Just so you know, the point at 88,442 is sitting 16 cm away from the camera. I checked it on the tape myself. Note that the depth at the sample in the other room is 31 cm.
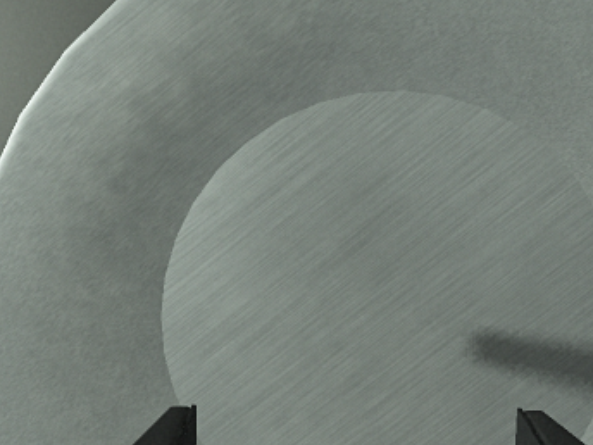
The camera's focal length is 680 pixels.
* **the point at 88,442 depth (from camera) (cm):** 16
